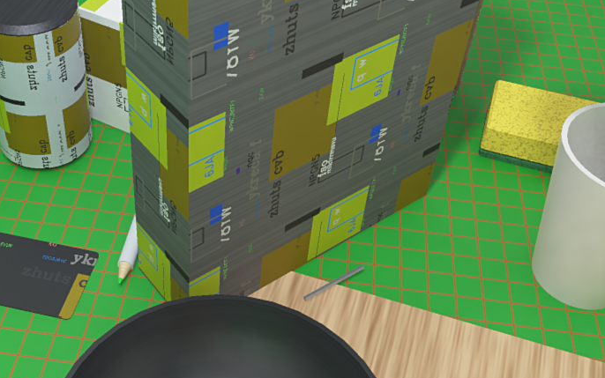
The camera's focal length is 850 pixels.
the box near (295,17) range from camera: 0.394 m
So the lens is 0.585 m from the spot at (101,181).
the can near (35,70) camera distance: 0.523 m
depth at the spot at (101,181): 0.585 m
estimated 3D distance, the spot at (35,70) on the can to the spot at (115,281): 0.142 m
